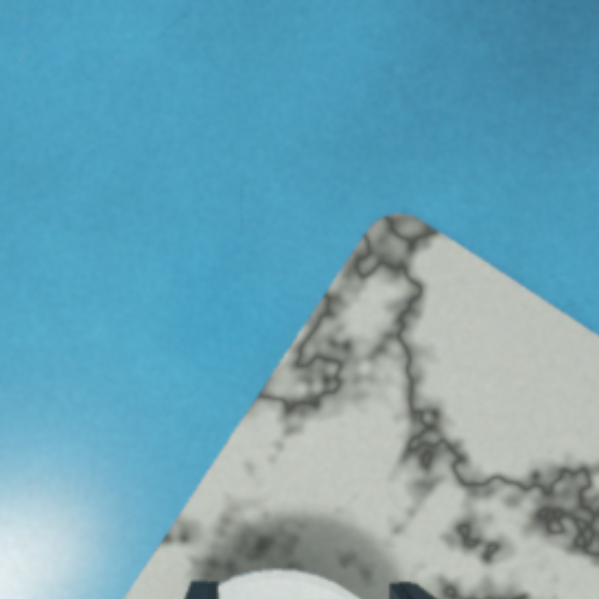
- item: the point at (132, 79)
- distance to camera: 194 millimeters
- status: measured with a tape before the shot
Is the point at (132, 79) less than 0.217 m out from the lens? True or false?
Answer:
true
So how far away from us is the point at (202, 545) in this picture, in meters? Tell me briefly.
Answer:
The z-distance from the camera to the point at (202, 545) is 0.208 m.
